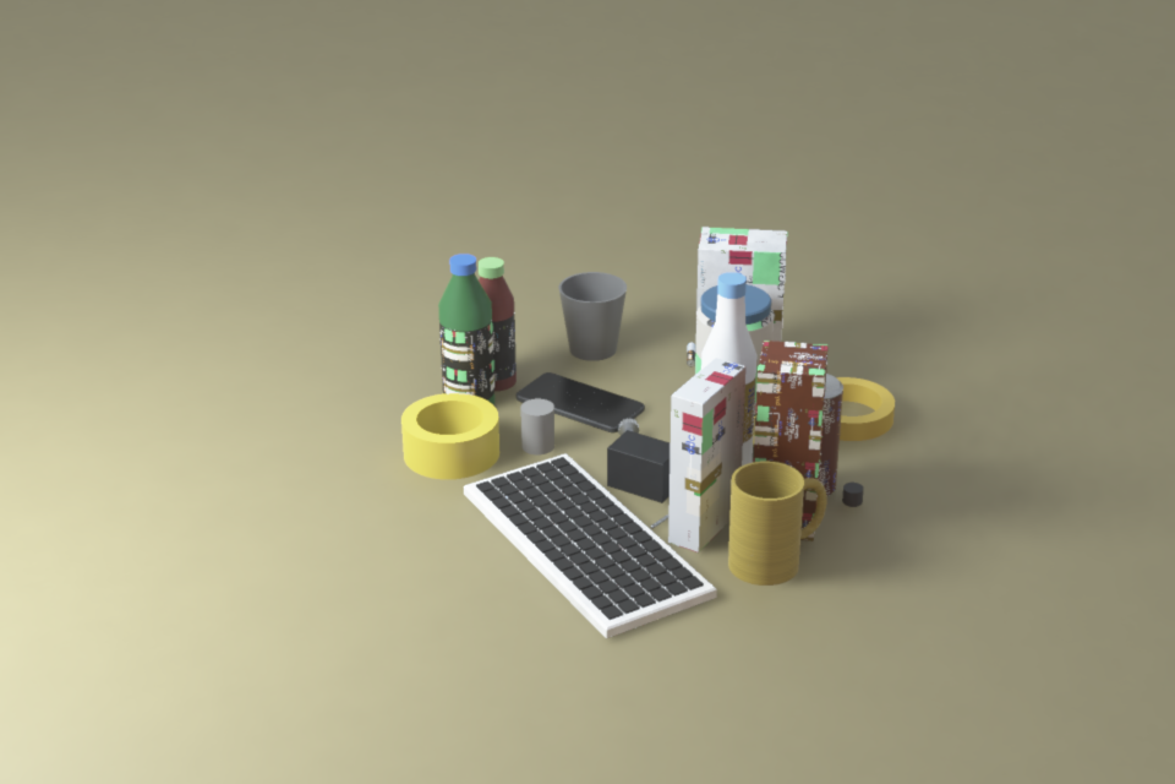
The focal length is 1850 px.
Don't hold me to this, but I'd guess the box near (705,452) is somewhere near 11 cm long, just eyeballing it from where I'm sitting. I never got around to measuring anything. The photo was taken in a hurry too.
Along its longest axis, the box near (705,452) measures 20 cm.
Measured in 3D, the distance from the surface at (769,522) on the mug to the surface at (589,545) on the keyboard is 20 cm.
